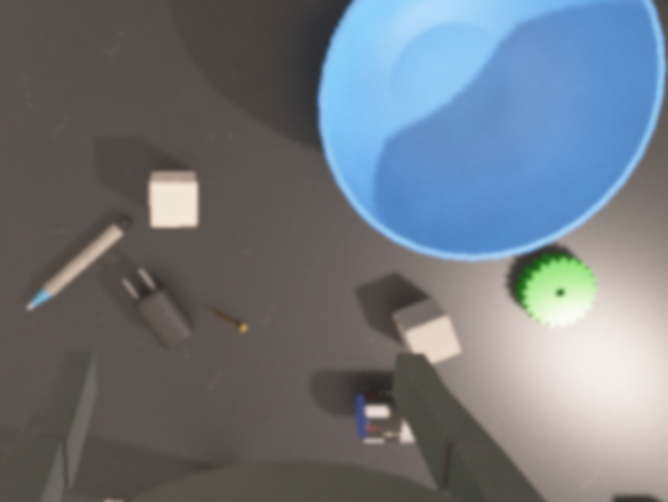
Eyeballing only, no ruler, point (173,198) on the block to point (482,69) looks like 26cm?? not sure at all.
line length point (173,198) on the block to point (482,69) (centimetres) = 20.6
